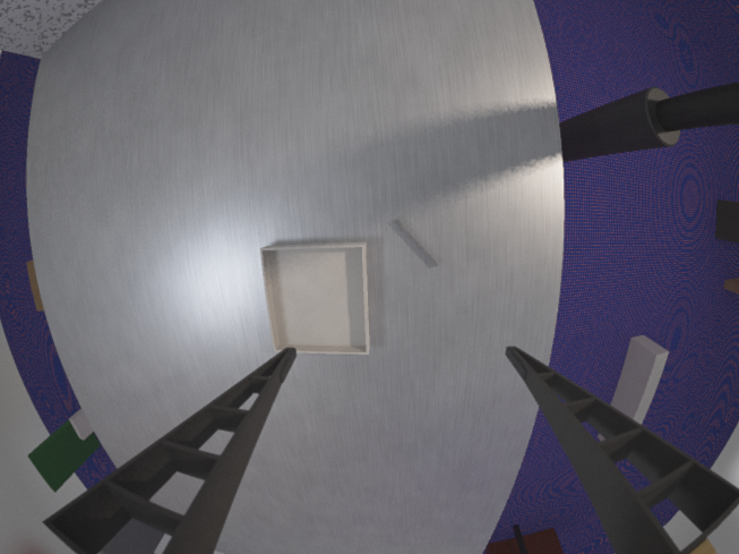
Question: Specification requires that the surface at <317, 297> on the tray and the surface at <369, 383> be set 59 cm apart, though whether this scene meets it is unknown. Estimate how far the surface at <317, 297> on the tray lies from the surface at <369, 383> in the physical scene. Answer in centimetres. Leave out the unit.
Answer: 13

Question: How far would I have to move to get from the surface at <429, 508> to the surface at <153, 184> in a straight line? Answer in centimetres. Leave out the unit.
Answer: 69.7

